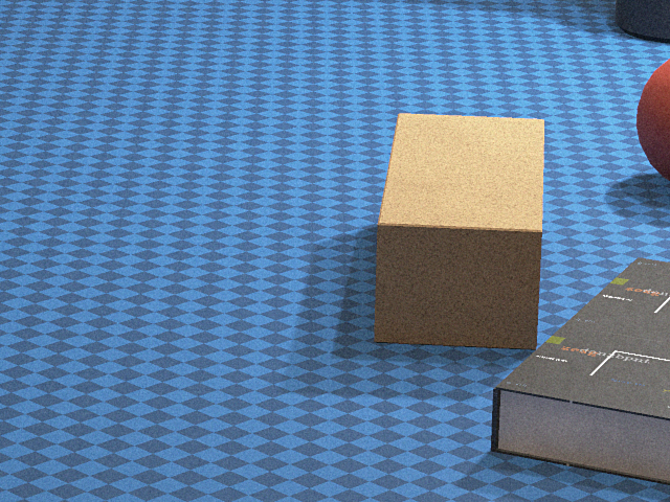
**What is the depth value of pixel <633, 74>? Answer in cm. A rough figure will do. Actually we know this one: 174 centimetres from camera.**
174 centimetres from the camera.

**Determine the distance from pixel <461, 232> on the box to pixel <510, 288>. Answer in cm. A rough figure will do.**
Straight line: 3 centimetres.

